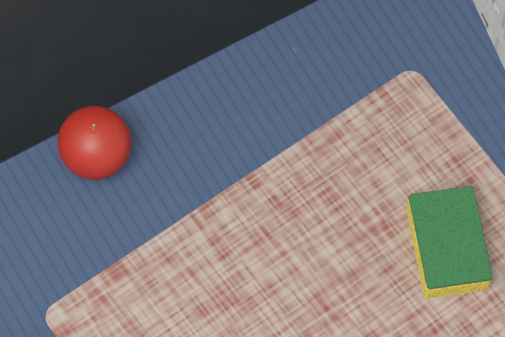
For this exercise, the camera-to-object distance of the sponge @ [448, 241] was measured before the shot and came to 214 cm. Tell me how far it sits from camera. 214 cm
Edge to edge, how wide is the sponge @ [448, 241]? 6 cm
